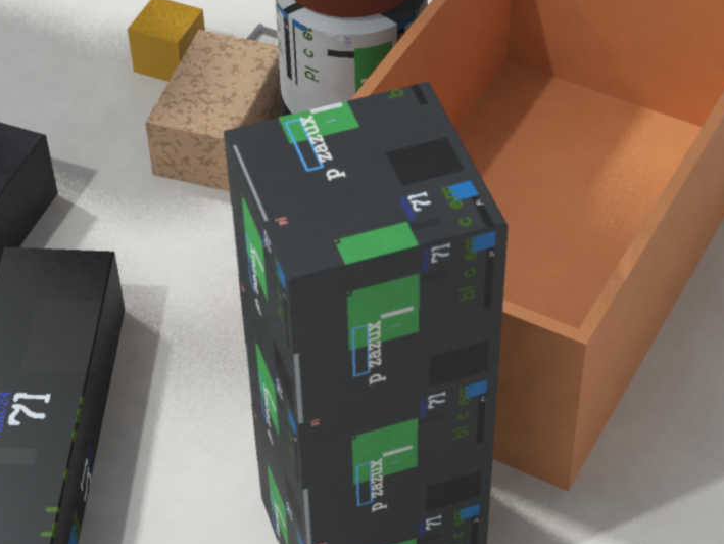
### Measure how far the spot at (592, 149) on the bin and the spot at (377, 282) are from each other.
0.317 m.

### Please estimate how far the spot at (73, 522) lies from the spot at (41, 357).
0.067 m.

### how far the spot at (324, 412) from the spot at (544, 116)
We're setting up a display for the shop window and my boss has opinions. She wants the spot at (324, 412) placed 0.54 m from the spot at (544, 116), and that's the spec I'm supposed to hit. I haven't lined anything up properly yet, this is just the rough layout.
0.314 m.

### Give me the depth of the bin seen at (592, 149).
0.802 m.

